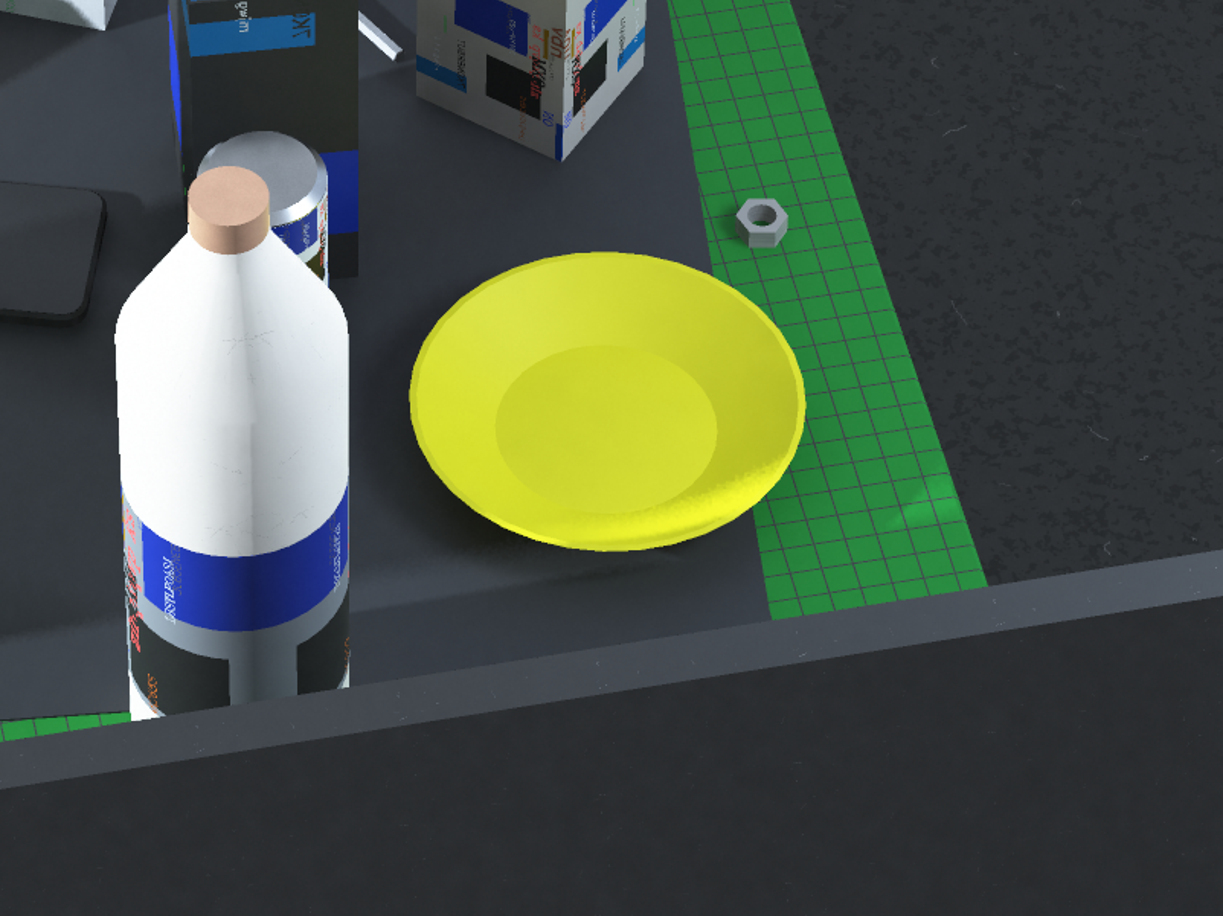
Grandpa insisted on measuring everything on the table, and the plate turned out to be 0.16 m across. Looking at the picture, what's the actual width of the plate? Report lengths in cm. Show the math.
Physical span = 16.0 cm (given)
So the width is 16.0 cm.
